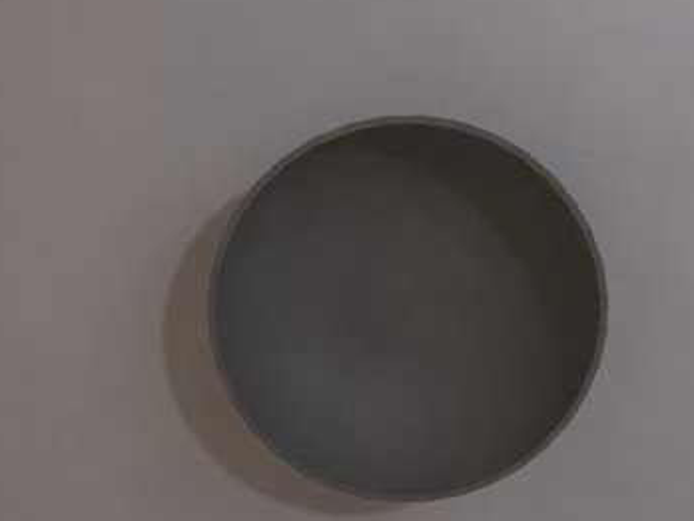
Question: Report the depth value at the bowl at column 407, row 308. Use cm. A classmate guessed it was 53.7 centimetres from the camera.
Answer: 42.2 centimetres

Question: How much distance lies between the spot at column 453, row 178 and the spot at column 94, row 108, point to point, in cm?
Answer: 15 centimetres

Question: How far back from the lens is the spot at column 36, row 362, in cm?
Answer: 43.9 centimetres

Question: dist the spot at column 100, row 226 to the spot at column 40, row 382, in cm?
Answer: 7.7 centimetres

